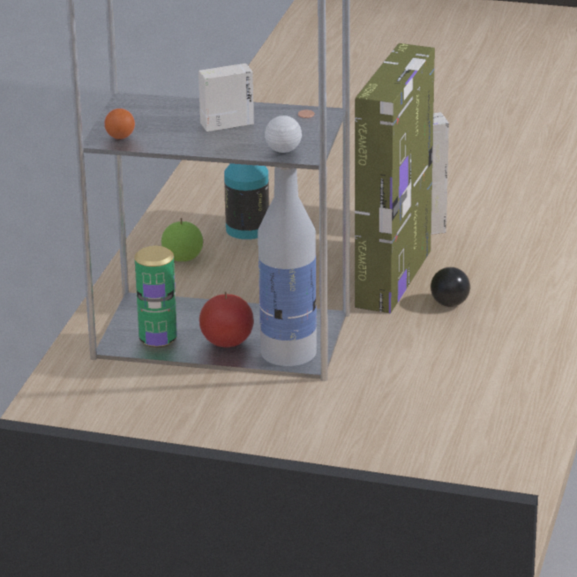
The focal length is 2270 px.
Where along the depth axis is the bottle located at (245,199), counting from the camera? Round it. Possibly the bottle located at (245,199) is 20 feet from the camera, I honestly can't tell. approximately 11 feet
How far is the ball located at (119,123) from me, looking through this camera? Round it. approximately 10 feet
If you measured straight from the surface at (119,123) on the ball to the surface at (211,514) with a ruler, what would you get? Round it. approximately 2 feet
